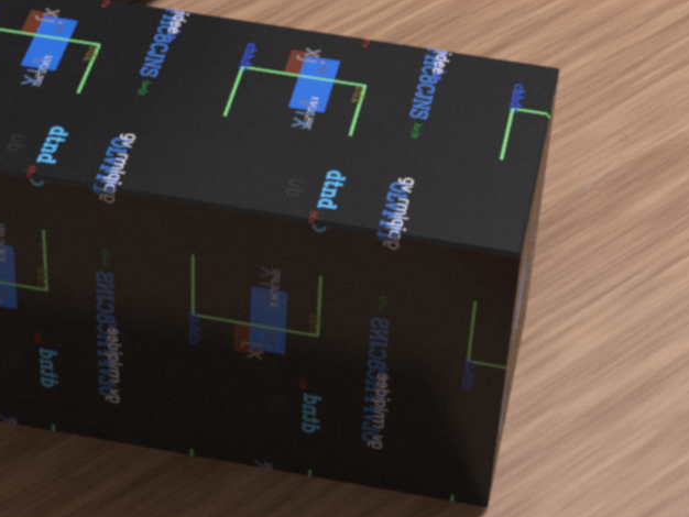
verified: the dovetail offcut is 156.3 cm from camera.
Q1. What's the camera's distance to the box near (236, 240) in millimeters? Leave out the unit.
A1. 466

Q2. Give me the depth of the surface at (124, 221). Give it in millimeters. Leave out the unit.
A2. 469

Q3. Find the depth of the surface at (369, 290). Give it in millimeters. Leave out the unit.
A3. 469

